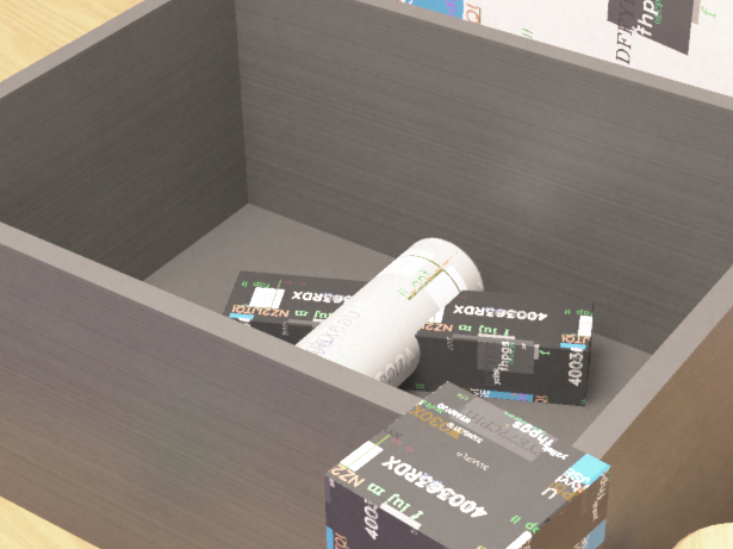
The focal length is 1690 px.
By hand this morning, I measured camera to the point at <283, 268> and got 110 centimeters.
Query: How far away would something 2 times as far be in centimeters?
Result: 220 centimeters
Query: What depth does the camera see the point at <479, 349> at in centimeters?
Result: 96.9 centimeters
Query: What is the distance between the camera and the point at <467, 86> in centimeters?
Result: 100 centimeters
